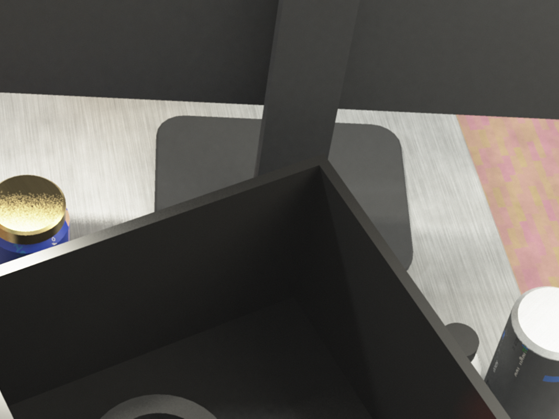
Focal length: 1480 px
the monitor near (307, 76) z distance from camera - 1131 millimeters
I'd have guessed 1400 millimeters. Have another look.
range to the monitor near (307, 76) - 1131 millimeters
